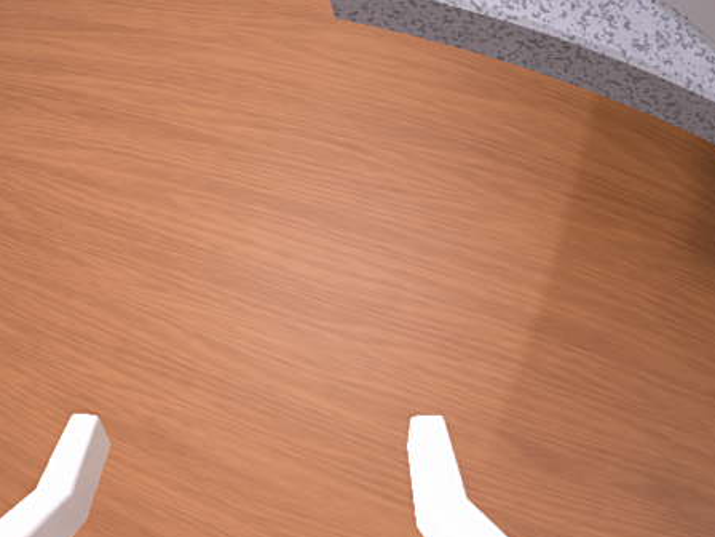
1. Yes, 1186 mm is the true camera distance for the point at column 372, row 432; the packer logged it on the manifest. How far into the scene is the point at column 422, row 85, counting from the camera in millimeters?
That's 1276 mm.
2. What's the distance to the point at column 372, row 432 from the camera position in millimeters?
1186 mm, as you mentioned.
